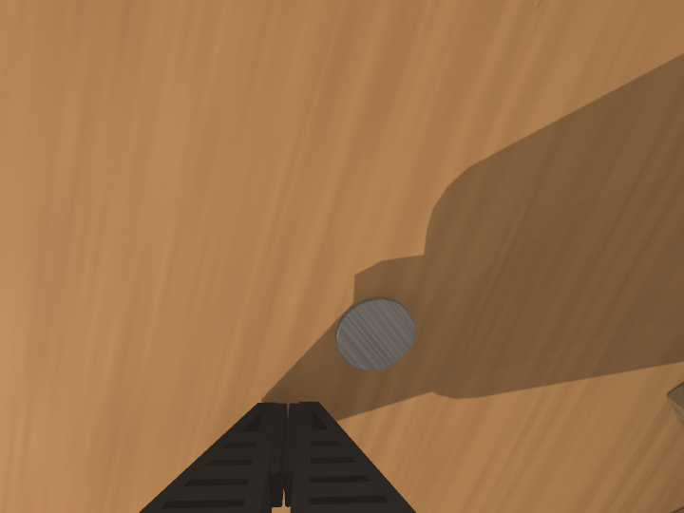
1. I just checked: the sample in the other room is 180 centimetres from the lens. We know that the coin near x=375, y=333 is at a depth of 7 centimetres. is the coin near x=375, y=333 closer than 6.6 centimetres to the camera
No
